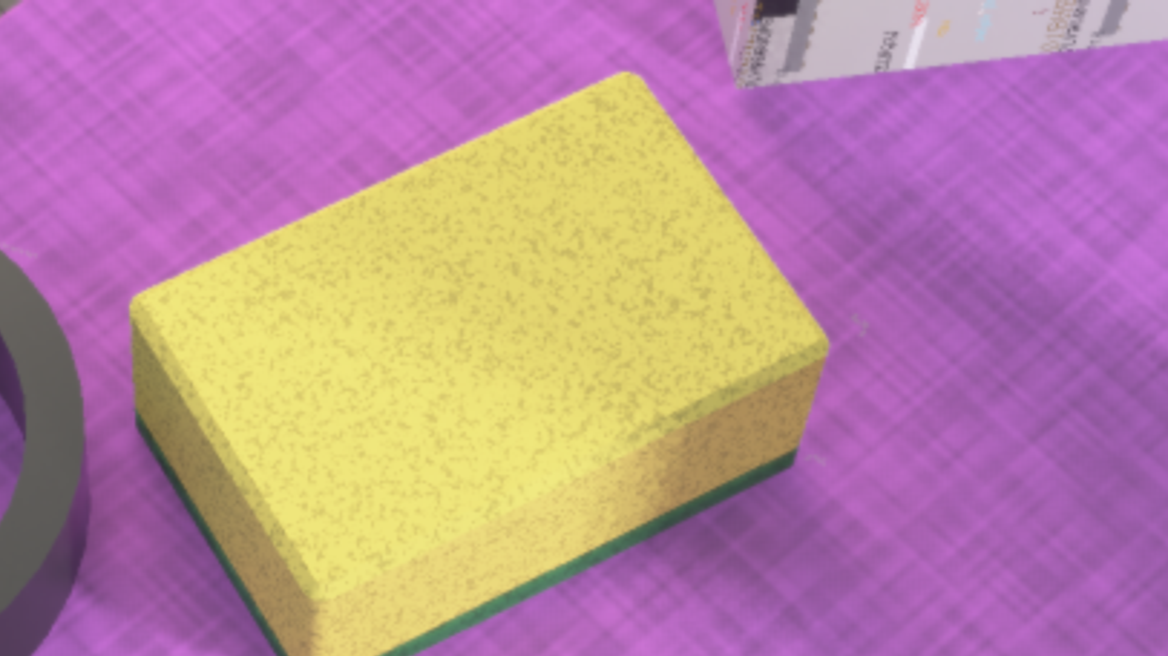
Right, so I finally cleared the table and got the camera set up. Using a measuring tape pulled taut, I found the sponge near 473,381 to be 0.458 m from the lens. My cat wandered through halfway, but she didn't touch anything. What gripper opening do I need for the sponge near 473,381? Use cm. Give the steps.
Depth = 45.8 cm (as stated)
Opposite edges: (381, 182), (577, 573)
Size in pixels = √((577 − 381)² + (573 − 182)²) = 437 px
Focal length ≈ 3440 px
Physical size = depth × size in pixels / focal length = 45.8 × 437 / 3440 = 5.8 cm
